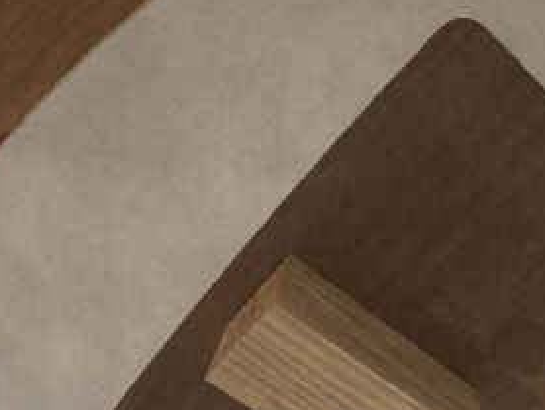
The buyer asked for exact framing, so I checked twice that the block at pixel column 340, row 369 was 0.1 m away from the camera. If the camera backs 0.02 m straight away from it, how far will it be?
0.12 m

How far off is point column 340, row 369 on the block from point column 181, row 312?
approximately 0.049 m

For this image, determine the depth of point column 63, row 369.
approximately 0.149 m

